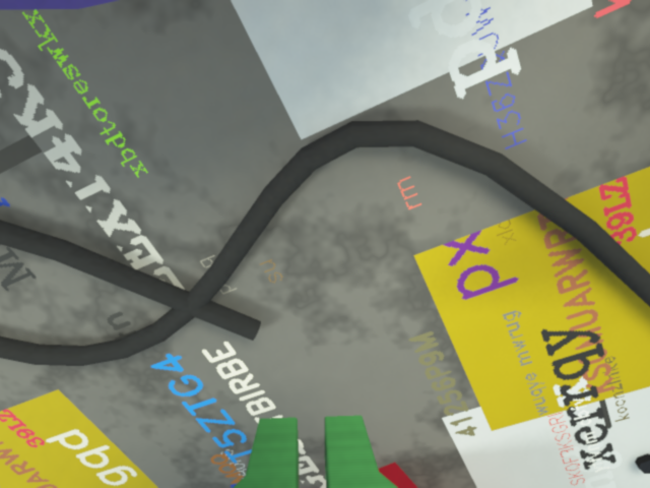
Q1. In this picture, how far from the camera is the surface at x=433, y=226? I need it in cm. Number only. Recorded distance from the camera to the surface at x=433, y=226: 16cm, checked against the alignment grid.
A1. 16

